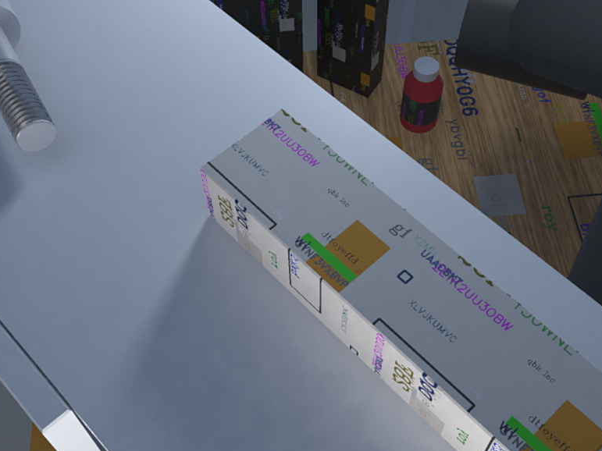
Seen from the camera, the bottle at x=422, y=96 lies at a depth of 1011 millimetres.
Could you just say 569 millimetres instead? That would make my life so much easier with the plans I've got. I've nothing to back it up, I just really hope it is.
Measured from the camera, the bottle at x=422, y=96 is 1011 millimetres away.
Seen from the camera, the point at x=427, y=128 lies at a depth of 1063 millimetres.
